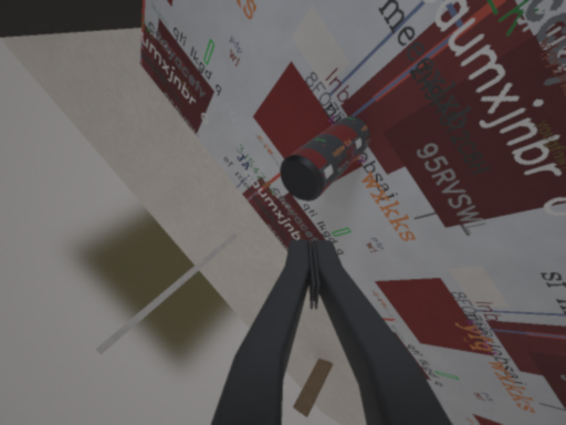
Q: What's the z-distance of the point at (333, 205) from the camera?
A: around 40.3 centimetres
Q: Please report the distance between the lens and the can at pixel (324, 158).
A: around 22.4 centimetres
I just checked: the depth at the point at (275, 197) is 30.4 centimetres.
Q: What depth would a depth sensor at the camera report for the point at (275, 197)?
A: 30.4 centimetres
